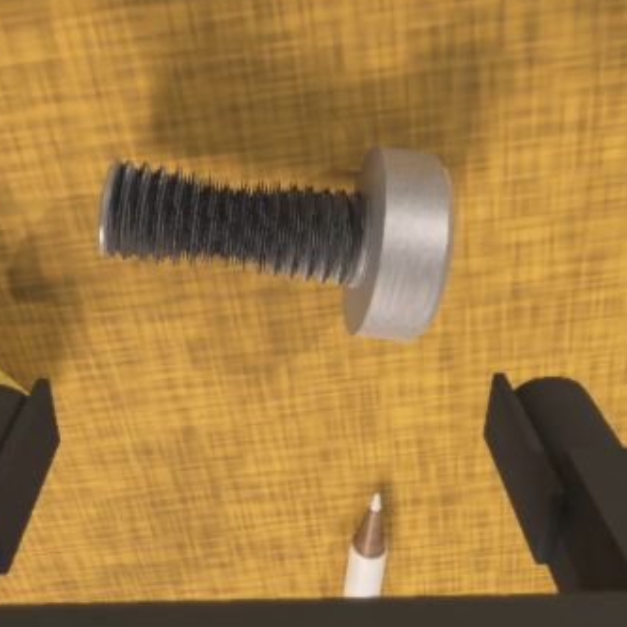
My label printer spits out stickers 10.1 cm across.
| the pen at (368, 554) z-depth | 20 cm. |
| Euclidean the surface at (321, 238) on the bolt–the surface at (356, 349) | 5.3 cm. |
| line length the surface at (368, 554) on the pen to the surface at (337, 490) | 1.9 cm. |
